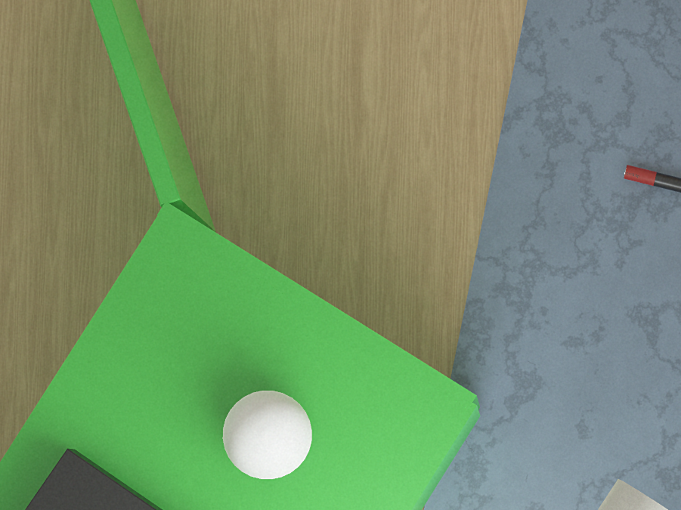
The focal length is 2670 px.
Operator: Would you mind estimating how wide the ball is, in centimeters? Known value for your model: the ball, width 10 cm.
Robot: 10 cm
